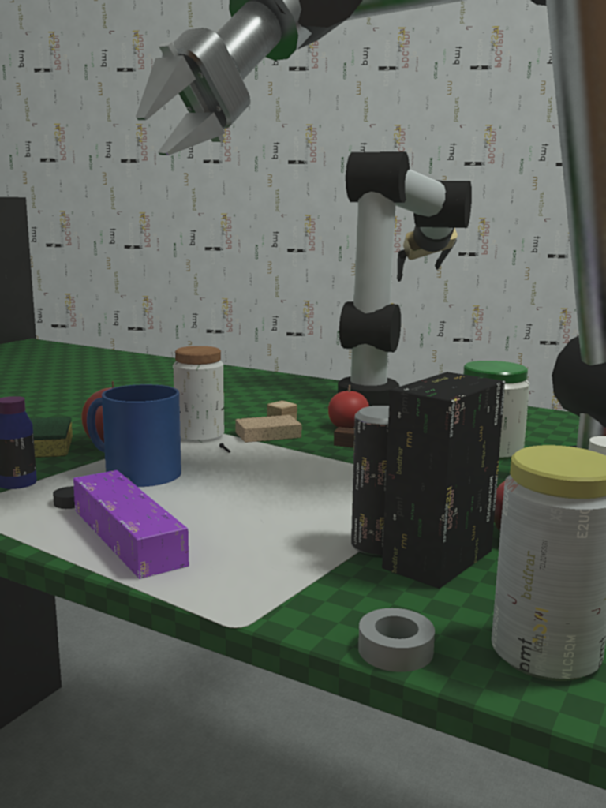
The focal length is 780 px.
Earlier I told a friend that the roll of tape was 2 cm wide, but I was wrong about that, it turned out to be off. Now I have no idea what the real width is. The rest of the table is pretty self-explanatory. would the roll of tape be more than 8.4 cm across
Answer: Nope.
